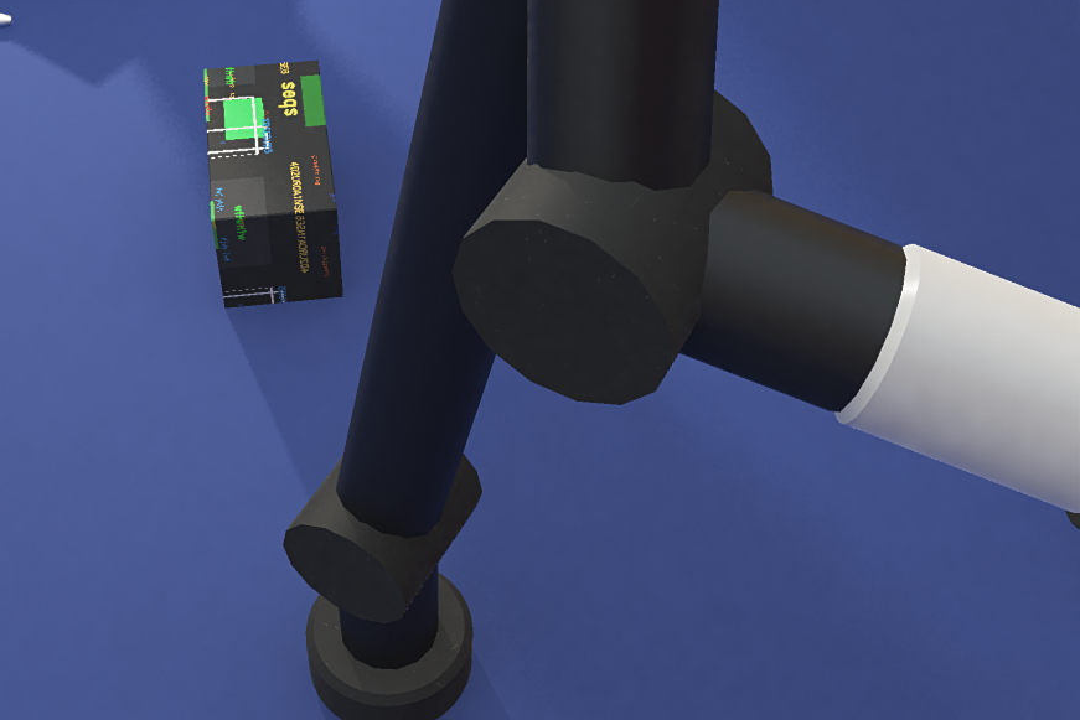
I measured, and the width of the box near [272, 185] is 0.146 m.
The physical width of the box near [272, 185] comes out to 0.146 m.
